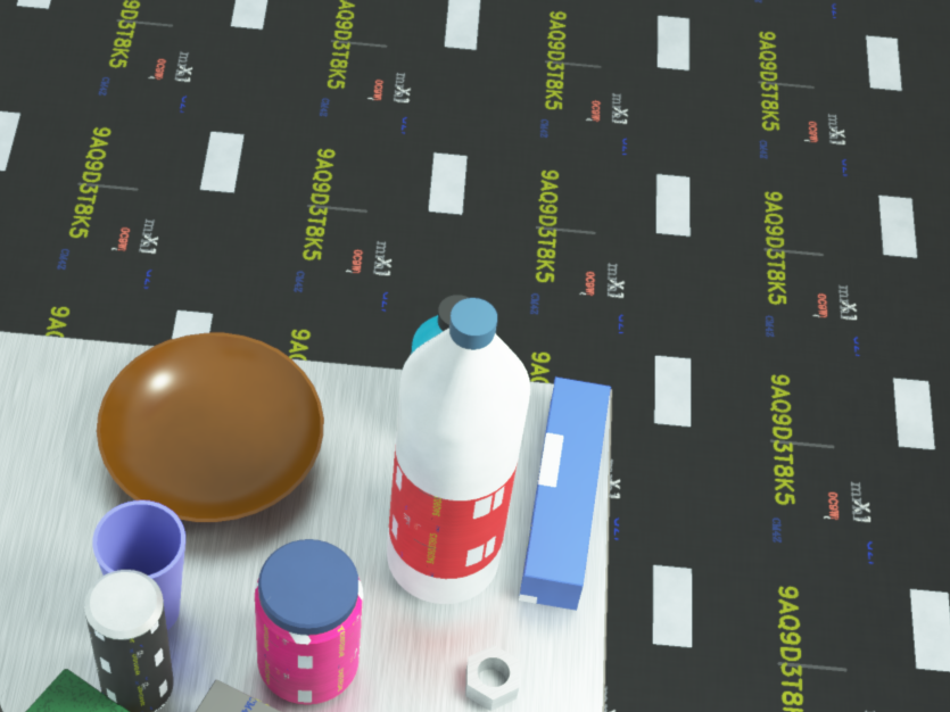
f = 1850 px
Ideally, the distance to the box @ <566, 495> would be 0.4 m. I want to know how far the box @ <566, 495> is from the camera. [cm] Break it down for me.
Physical size ≈ 4.6 cm
Endpoints: (536, 489), (594, 498)
Apparent size = √((594 - 536)² + (498 - 489)²) = 59 px
Distance = focal length × physical size / apparent size = 1850 × 4.6 / 59 = 144.2 cm
